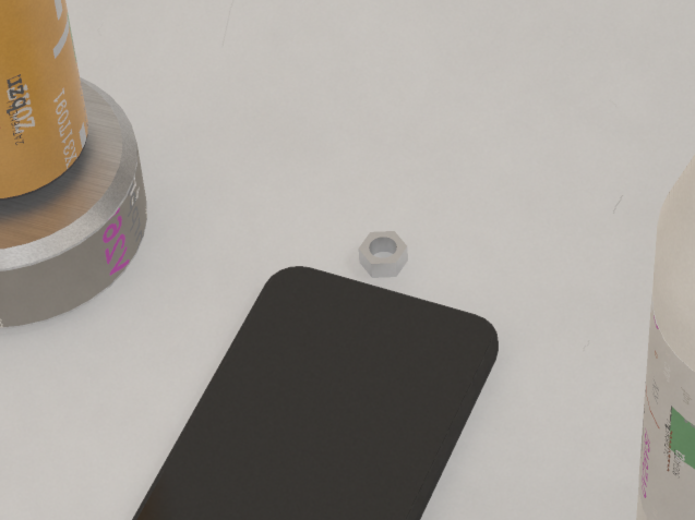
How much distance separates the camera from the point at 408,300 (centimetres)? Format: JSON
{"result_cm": 72}

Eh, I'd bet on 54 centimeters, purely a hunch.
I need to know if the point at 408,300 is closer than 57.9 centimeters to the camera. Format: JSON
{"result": false}

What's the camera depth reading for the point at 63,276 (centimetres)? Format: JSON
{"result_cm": 71.6}

